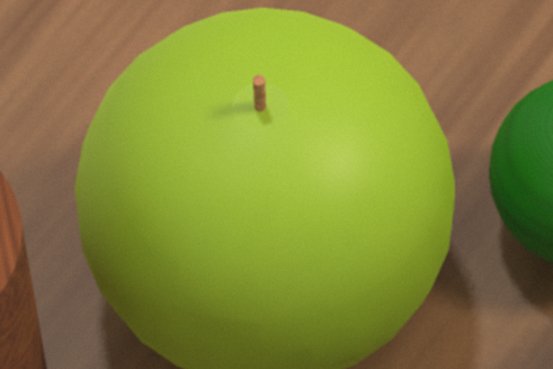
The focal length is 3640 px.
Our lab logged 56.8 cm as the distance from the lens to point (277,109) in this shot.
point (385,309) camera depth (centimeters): 57.7
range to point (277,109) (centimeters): 56.8
